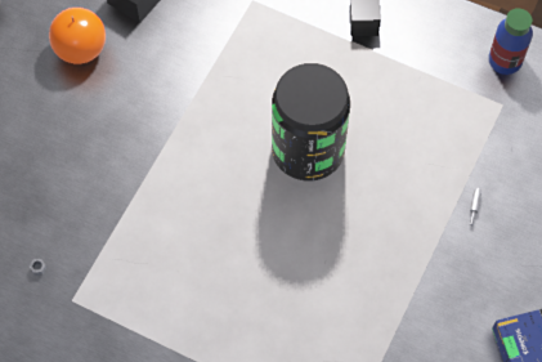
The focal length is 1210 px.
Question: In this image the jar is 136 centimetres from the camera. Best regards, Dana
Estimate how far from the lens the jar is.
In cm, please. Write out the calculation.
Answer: Distance ≈ 136.0 cm (from the question)
Answer: 136.0 cm
